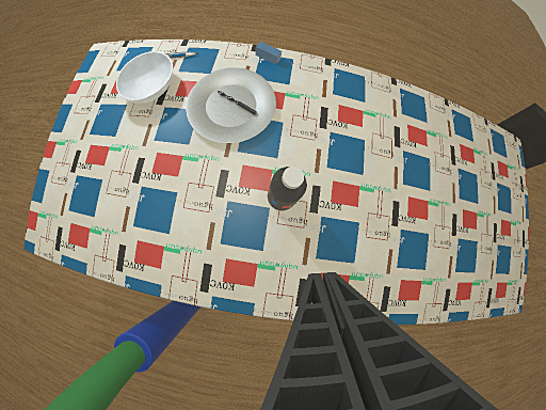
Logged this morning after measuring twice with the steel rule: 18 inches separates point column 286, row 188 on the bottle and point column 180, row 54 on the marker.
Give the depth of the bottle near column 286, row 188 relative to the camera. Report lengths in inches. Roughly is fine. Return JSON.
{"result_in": 15}

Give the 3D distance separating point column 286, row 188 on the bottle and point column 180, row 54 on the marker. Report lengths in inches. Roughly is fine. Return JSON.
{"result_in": 18}

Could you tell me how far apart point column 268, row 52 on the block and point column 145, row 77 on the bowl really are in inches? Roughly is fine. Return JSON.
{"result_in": 12}

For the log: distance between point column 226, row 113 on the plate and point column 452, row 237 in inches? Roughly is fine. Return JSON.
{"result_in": 24}

